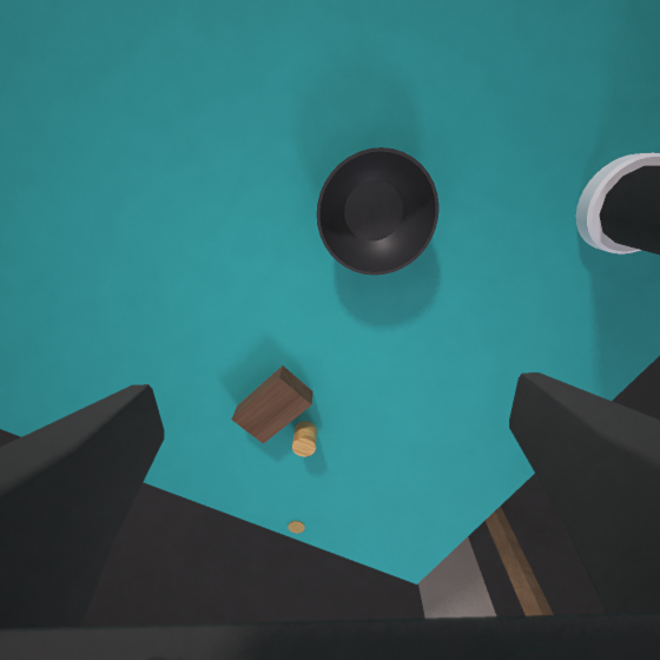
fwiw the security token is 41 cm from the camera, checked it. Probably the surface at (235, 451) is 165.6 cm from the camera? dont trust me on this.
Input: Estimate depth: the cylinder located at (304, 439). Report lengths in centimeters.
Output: 43.6 cm
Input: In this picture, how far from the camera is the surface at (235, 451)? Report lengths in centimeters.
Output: 48.8 cm
